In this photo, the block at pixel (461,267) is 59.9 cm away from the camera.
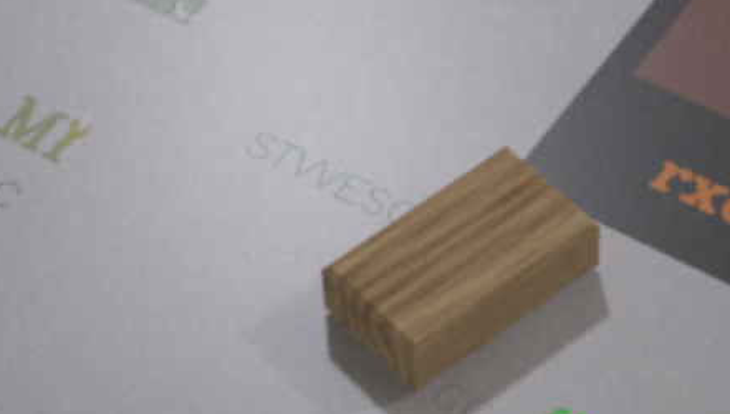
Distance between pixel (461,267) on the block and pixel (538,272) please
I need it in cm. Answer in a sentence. It comes to 1.6 centimeters.
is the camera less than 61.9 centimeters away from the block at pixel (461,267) yes
